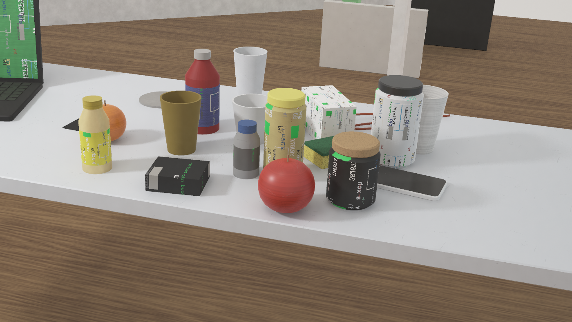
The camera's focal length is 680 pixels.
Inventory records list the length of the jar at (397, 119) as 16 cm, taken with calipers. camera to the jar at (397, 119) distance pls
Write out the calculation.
Physical size ≈ 16.0 cm (given)
Edges: (390, 167), (401, 75)
Apparent size = √((401 - 390)² + (167 - 75)²) = 93 px
Distance from the camera = focal length · physical size / apparent size = 680 · 16.0 / 93 = 117.0 cm
